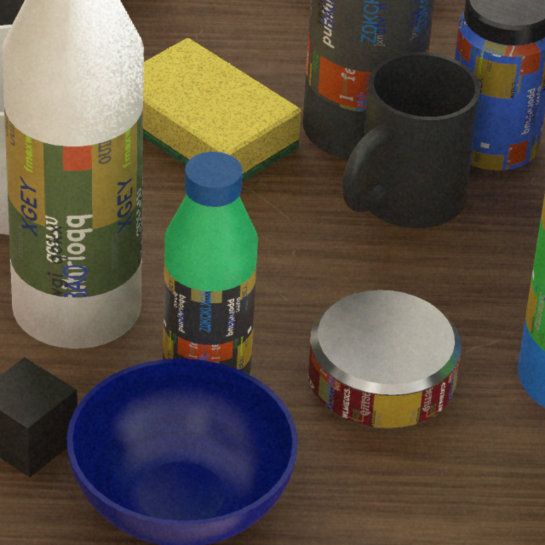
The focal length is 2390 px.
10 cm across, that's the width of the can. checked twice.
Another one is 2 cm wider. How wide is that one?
12 cm
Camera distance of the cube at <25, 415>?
154 cm
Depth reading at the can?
160 cm
